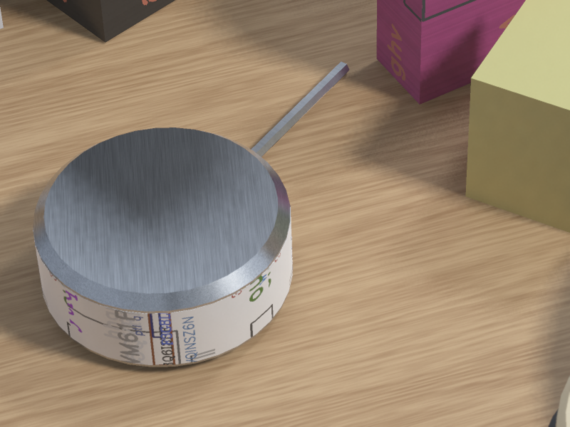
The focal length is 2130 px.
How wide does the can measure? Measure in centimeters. 8.3 centimetres
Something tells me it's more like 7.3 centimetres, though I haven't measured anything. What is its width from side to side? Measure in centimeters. 8.3 centimetres
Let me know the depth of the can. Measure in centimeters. 68.8 centimetres
